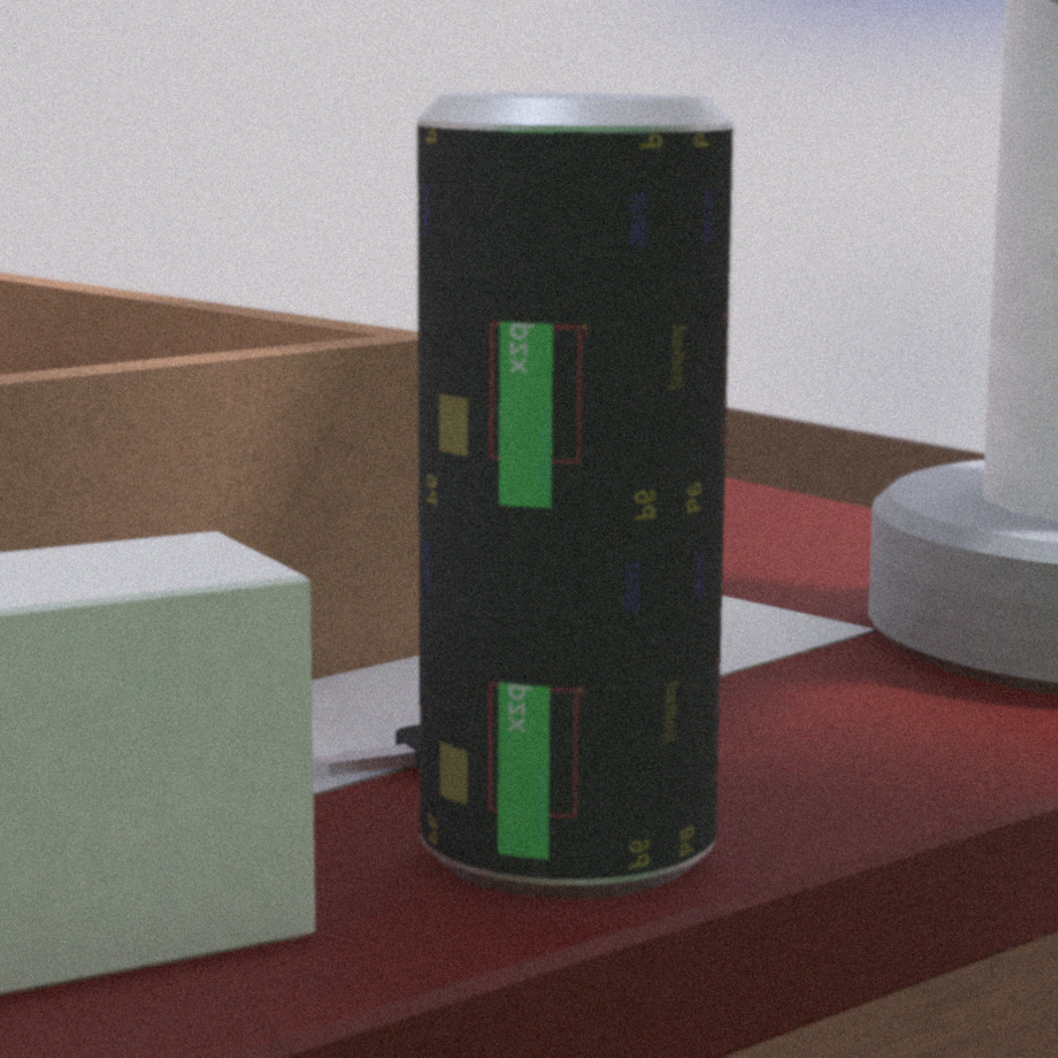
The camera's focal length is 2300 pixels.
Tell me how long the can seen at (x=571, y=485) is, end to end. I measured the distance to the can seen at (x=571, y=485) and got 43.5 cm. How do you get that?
Depth = 43.5 cm (given)
Edge pixels: (575, 93), (575, 898)
Apparent size = 898 - 93 = 805 px
Actual size = depth * apparent size / focal length = 43.5 * 805 / 2300 = 15.2 cm
